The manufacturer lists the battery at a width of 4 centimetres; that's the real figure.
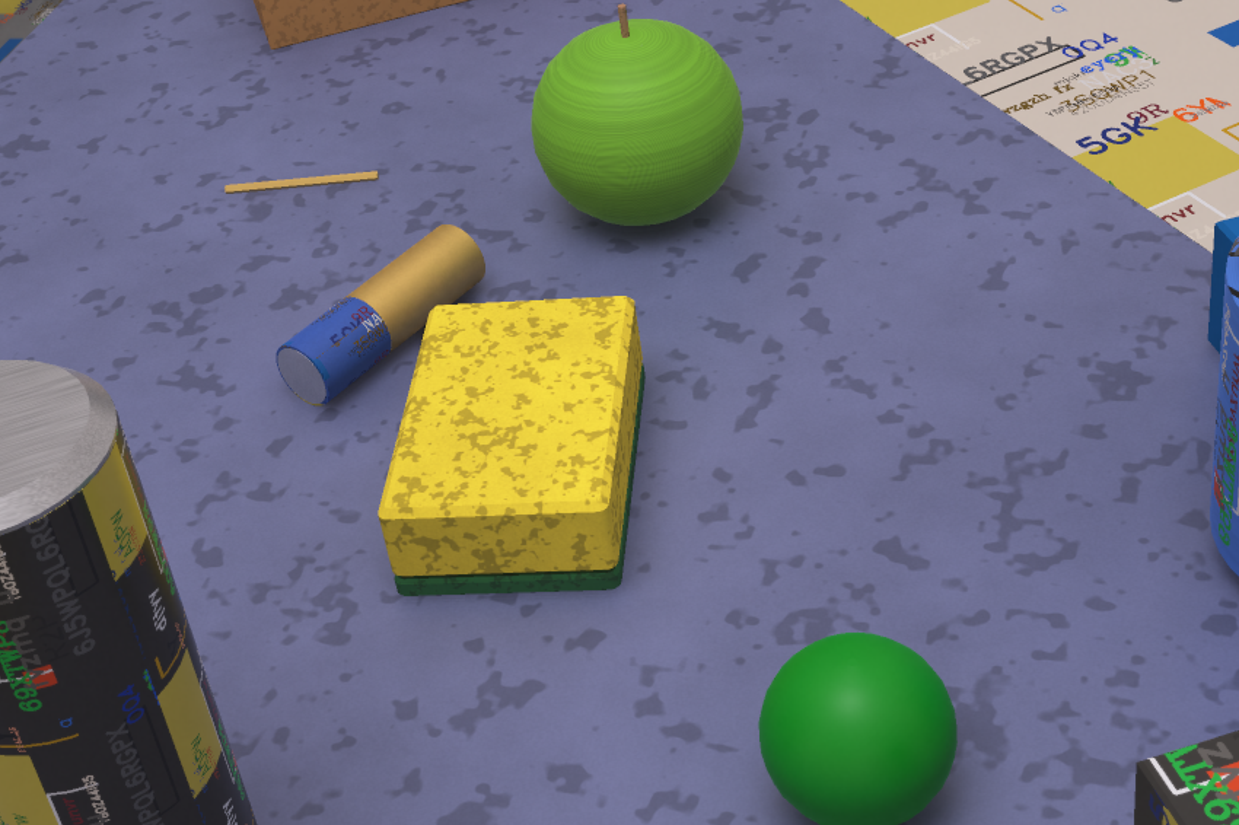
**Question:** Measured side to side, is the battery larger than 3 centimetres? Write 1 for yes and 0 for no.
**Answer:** 1

